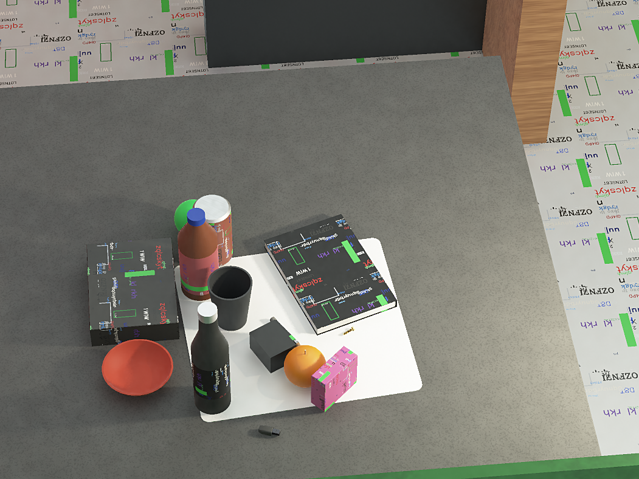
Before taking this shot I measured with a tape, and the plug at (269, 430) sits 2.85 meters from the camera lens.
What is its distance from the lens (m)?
2.85 meters.
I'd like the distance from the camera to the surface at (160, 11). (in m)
4.89 meters.
